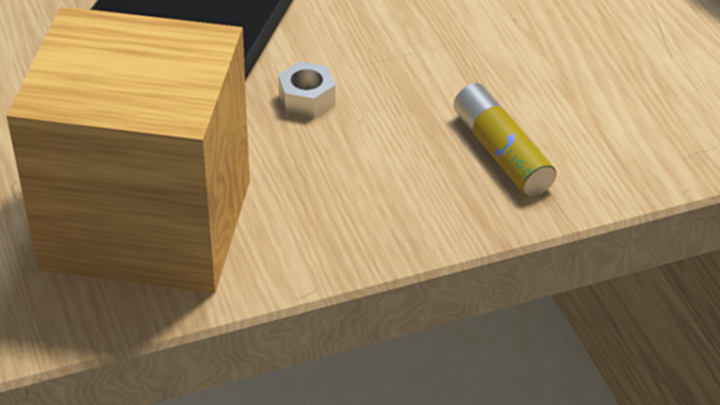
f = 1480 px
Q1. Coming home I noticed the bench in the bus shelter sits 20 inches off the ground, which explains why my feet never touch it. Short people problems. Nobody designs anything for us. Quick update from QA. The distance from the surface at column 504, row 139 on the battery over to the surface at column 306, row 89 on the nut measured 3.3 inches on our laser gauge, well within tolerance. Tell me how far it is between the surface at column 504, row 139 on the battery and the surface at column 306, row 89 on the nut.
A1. 3.3 inches

